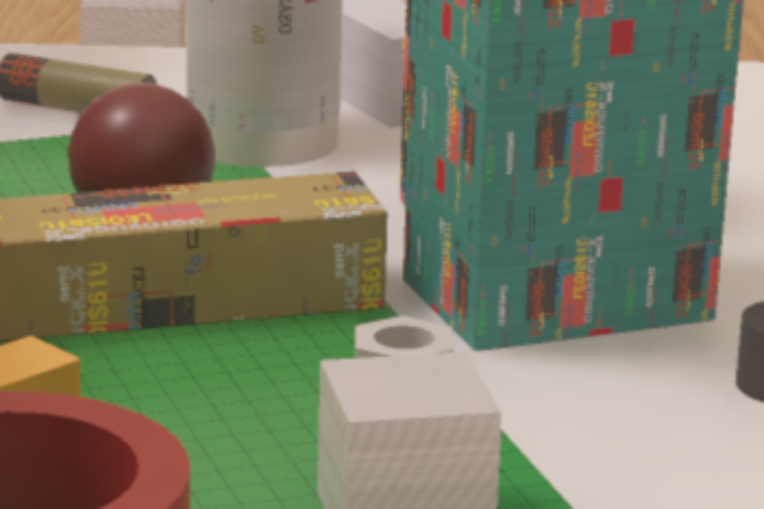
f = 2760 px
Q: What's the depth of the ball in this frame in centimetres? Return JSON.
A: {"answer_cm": 103.1}
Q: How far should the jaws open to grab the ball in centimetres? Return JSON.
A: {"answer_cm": 5.3}
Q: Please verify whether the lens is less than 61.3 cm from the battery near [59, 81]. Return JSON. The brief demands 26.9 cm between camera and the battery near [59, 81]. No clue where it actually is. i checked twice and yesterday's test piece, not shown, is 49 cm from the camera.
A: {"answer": false}
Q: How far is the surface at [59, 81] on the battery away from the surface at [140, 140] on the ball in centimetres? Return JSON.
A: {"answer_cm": 16.6}
